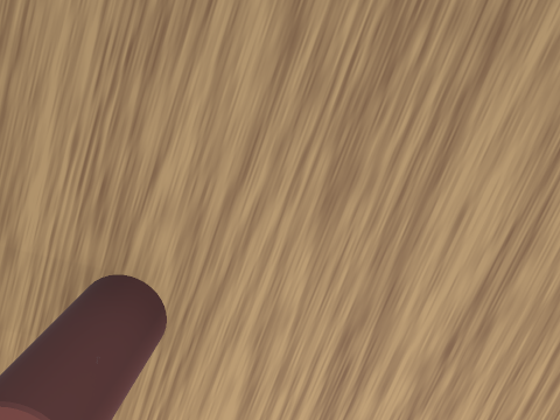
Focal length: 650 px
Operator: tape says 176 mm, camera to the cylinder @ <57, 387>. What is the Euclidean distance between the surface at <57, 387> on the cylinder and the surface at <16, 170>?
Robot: 95 mm.
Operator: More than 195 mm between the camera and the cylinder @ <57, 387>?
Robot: Nope.
